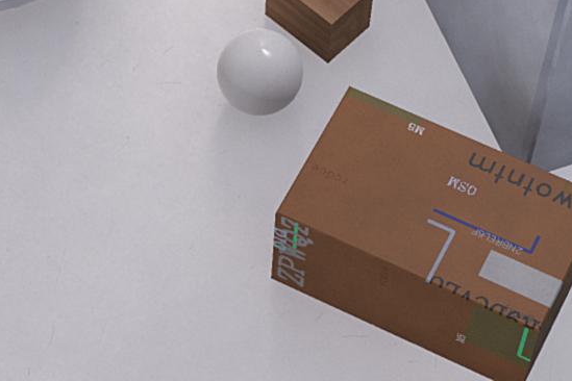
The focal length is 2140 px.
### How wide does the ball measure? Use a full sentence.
The true width of the ball is 4.2 cm.

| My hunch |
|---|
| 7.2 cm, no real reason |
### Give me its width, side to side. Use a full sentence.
Edge to edge, the ball spans 4.2 cm.

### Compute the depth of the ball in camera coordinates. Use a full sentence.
The camera depth at the ball is 103 cm.

